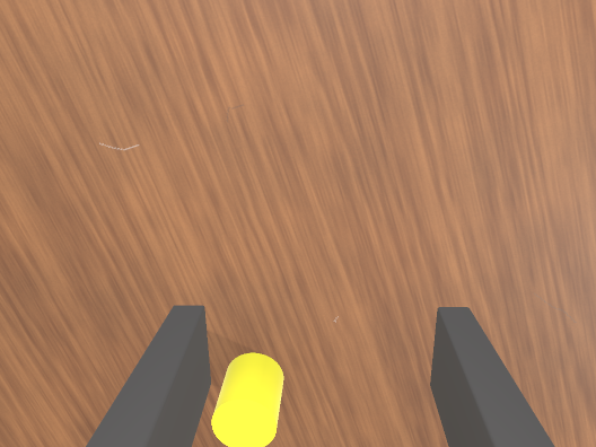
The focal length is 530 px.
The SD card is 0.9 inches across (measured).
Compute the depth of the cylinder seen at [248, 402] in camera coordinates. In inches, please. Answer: Measured from the camera, the cylinder seen at [248, 402] is 9.8 inches away.
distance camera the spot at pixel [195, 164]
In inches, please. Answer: The camera is separated from the spot at pixel [195, 164] by 9.7 inches.
